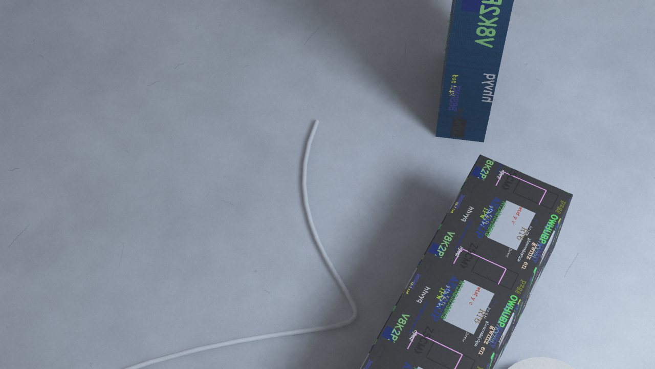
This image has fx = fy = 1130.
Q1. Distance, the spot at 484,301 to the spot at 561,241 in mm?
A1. 126 millimetres

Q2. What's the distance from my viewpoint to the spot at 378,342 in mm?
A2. 663 millimetres

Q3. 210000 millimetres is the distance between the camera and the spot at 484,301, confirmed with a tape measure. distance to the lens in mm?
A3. It looks closer to 677 millimetres, so I'd double-check that 210000 millimetres.

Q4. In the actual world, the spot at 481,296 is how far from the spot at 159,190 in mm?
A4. 252 millimetres

